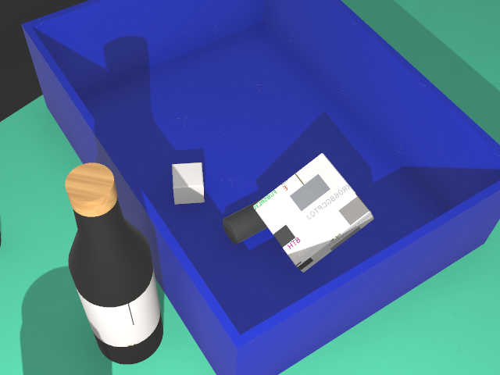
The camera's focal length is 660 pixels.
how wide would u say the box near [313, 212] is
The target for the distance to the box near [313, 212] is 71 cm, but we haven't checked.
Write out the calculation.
Depth ≈ 60.0 cm
Opposite edges: (277, 239), (349, 185)
Size in pixels = √((349 − 277)² + (239 − 185)²) = 90 px
Actual size = depth × size in pixels / focal length = 60.0 × 90 / 660 = 8.2 cm
